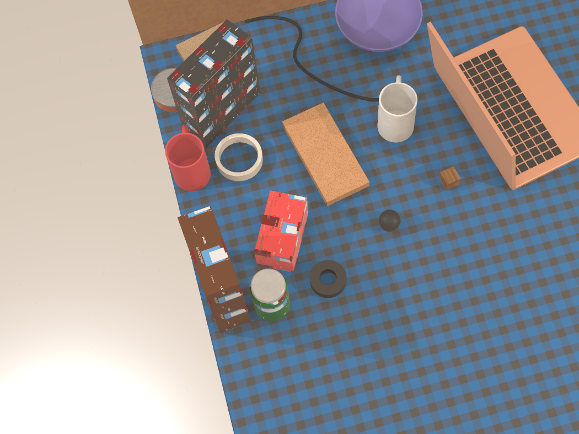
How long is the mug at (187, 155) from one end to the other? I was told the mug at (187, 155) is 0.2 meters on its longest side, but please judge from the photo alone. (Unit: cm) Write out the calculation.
Depth ≈ 202.6 cm
Endpoints: (178, 134), (198, 189)
Size in the image = √((198 - 178)² + (189 - 134)²) = 59 px
Focal length ≈ 1070 px
True size = depth · size in the image / focal length = 202.6 · 59 / 1070 = 11.2 cm
